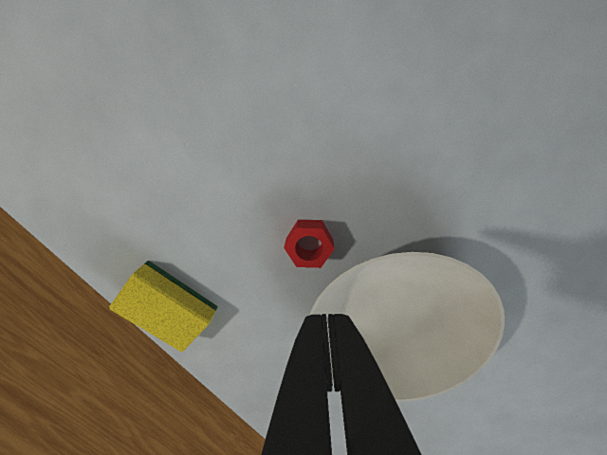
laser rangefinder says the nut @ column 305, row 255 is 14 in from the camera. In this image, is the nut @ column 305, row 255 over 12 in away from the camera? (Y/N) Y
